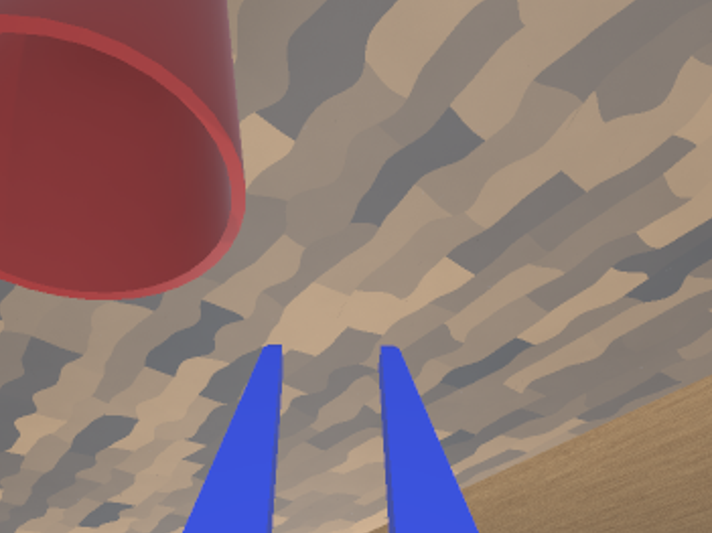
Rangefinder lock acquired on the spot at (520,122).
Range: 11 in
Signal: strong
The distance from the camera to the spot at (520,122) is 11 in.
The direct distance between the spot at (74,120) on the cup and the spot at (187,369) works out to 10 in.
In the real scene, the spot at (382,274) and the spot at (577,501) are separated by 112 in, point to point.
